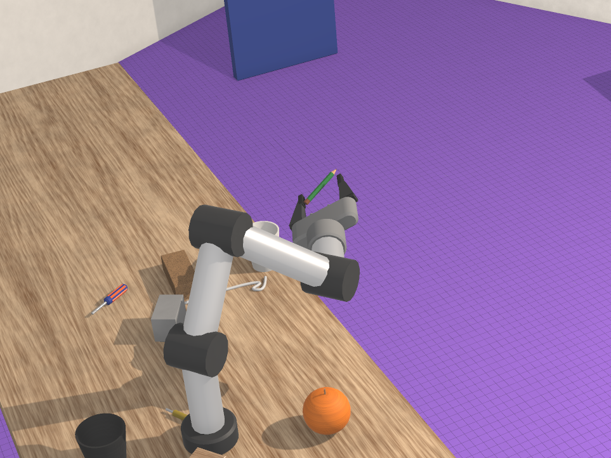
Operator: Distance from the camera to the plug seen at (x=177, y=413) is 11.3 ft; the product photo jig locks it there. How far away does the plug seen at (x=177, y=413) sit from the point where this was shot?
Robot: You said it's 11.3 ft.
